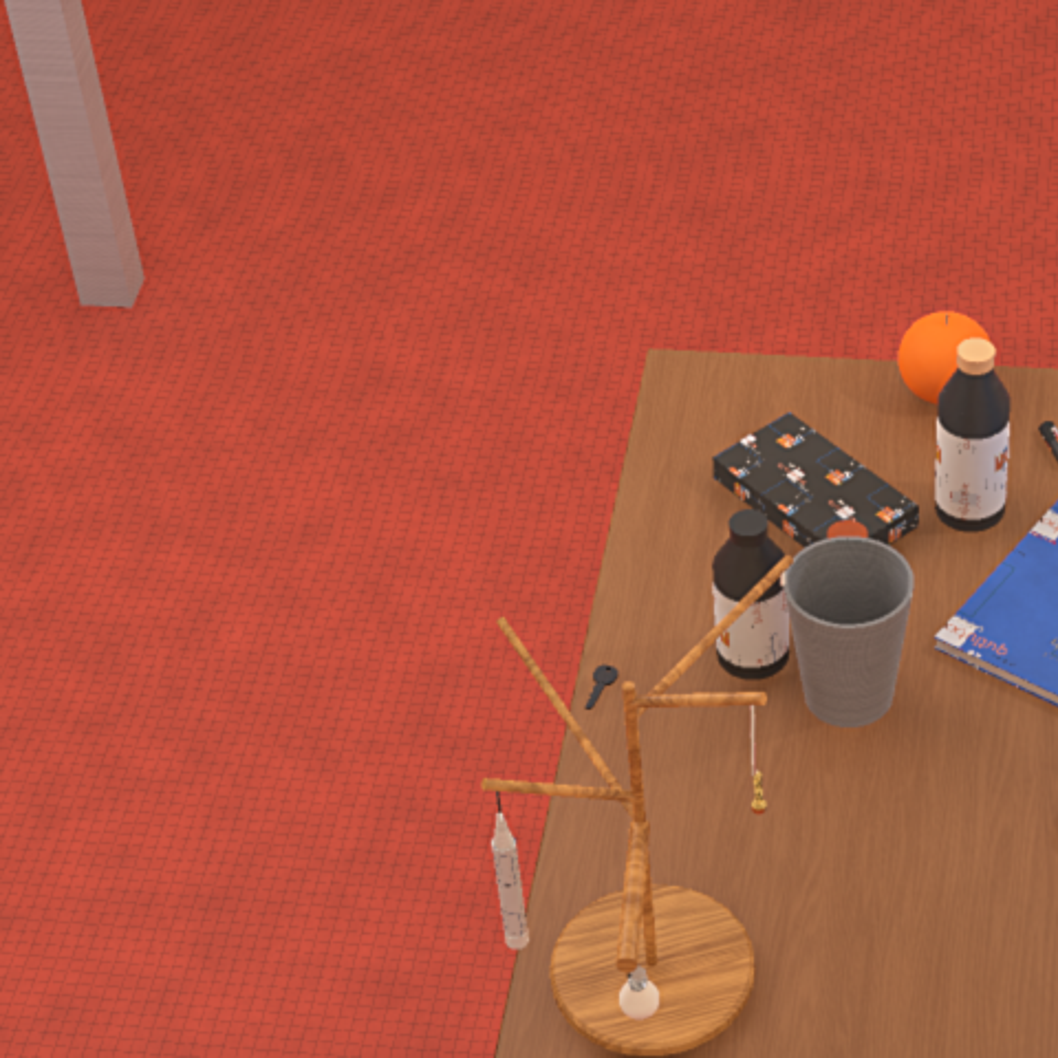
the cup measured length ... 0.13 meters.
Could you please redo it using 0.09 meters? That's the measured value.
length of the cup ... 0.09 meters.
